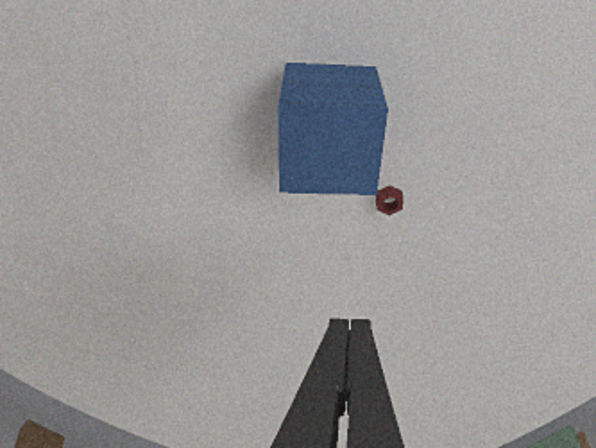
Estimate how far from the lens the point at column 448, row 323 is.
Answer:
The point at column 448, row 323 sits about 309 millimetres away.
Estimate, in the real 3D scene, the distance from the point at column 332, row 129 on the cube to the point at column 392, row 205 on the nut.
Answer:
Just about 82 millimetres.
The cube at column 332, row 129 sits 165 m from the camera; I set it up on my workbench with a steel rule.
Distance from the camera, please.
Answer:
I think there's been a mix-up: it looks like 165 millimetres, not 165 m.
